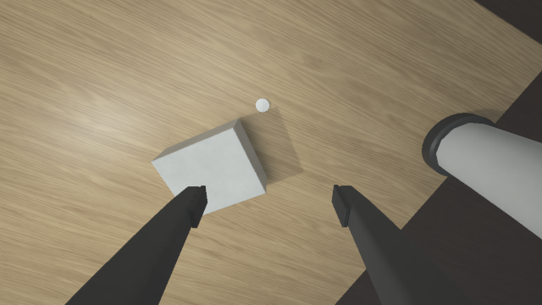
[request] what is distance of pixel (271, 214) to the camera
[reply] About 15 inches.
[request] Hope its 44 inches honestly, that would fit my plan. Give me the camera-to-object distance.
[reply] About 15 inches.
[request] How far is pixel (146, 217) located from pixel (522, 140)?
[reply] About 20 inches.
